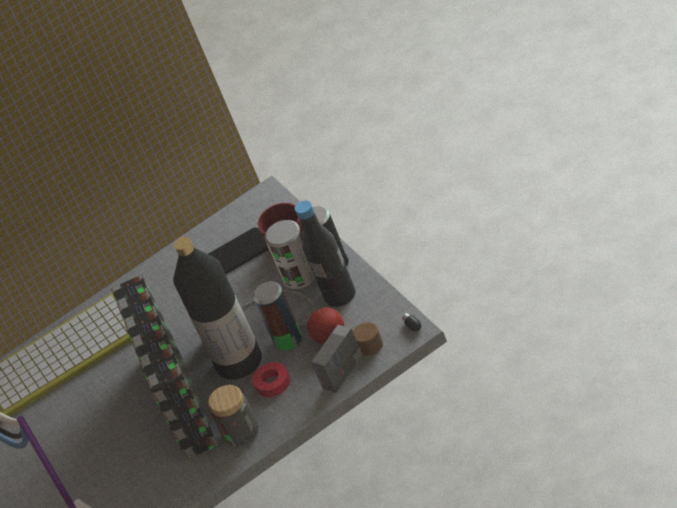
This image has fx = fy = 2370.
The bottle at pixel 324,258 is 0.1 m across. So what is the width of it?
0.1 m.
